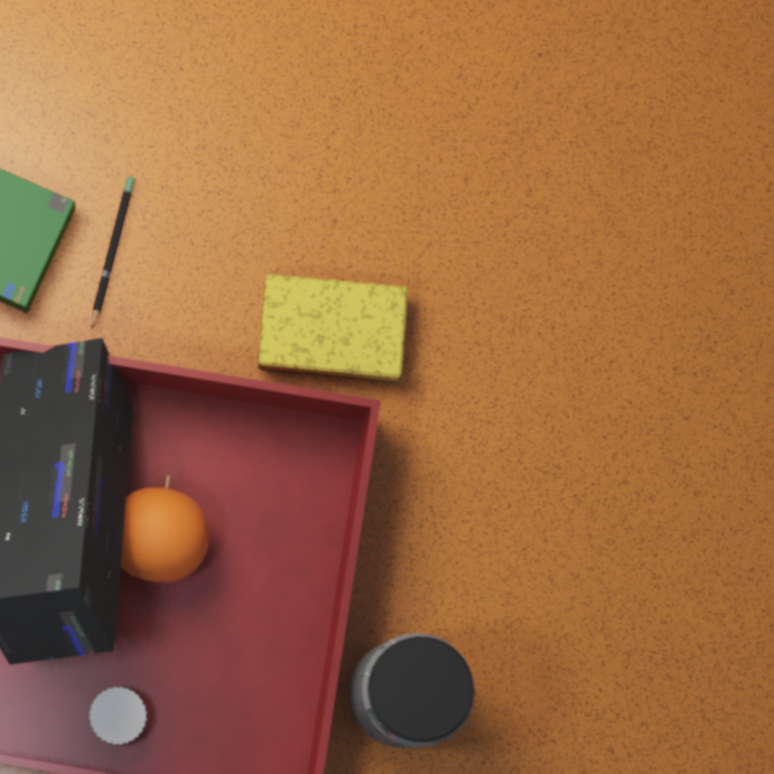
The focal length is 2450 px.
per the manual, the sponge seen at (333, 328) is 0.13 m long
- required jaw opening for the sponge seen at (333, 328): 0.09 m
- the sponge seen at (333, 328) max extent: 0.13 m
